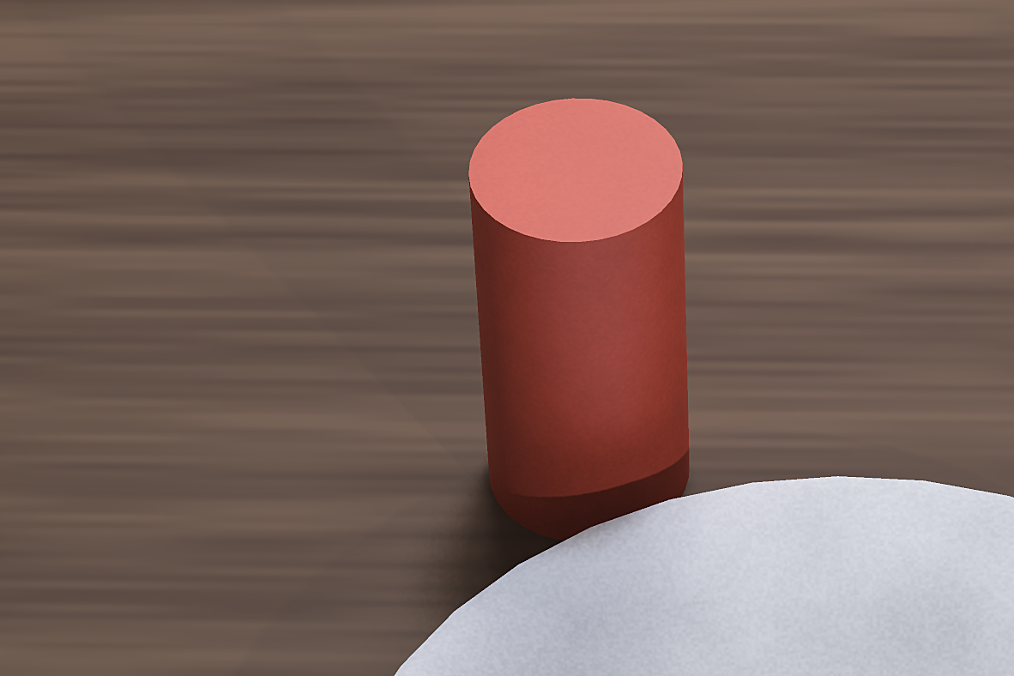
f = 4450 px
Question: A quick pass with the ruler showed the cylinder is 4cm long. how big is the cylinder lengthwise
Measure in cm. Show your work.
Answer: Physical size ≈ 4.0 cm (given)
There's nothing to calculate: the length is 4.0 cm.
